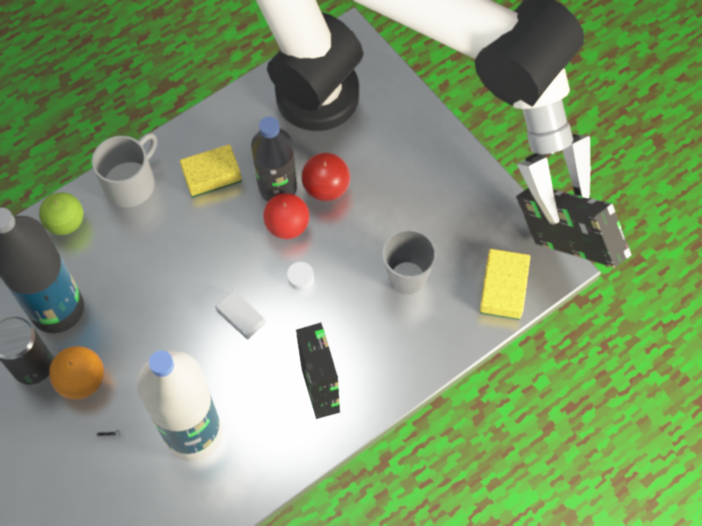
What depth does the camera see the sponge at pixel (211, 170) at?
It's about 1.9 m away.
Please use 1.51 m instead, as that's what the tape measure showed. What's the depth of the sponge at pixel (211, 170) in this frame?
No need to estimate: it's 1.51 m.
